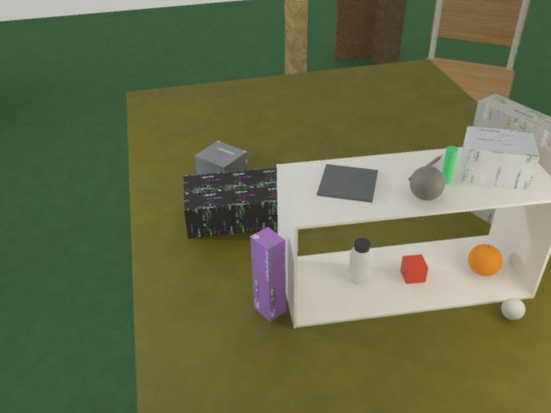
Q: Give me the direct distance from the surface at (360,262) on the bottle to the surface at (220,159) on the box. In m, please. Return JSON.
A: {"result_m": 0.464}
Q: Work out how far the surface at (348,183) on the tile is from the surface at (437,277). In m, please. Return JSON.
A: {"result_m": 0.303}
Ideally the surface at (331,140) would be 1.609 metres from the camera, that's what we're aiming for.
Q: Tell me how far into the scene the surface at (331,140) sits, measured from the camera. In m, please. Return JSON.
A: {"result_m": 1.56}
